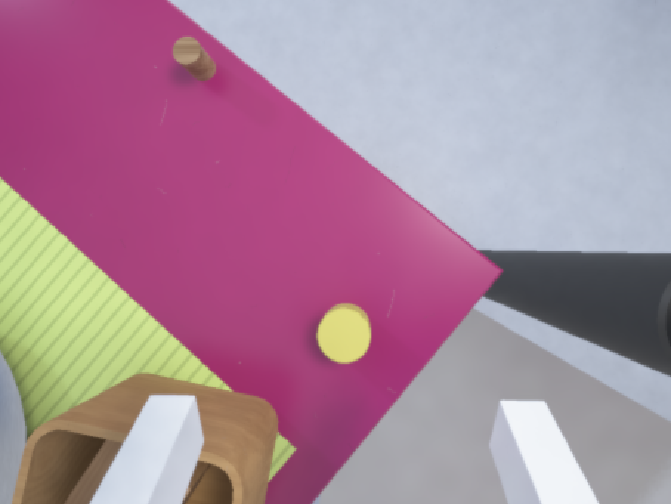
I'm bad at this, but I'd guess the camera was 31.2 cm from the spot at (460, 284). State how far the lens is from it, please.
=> 27.9 cm.
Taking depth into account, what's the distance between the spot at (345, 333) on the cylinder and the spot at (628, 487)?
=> 34.8 cm.
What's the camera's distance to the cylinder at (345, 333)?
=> 26.2 cm.
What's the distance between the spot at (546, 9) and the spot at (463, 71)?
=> 32.1 cm.
